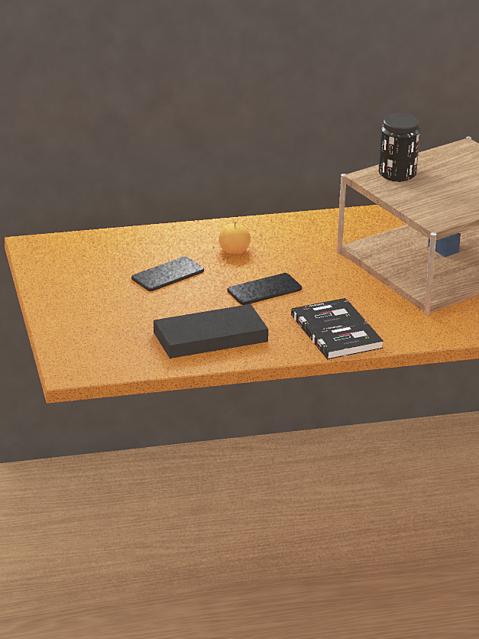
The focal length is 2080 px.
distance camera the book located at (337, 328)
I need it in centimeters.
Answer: 412 cm
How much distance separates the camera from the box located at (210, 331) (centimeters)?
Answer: 407 cm
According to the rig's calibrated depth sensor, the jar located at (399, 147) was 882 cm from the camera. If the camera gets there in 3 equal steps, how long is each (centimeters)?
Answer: 294 cm
